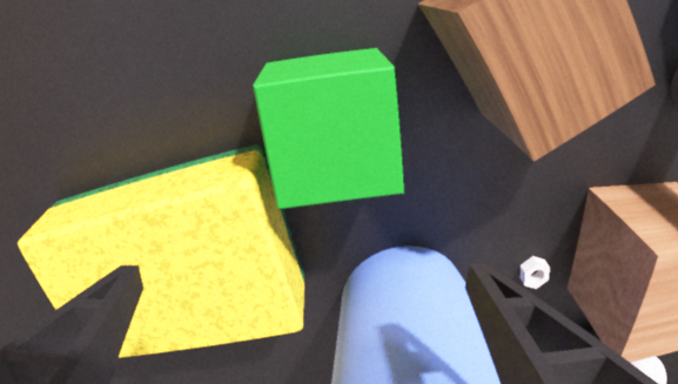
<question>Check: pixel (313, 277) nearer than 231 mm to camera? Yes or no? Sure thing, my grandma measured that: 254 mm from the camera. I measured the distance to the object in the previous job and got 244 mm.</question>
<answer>No.</answer>
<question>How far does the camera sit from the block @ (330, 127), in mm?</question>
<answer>166 mm.</answer>
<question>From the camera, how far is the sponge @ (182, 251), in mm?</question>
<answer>191 mm.</answer>
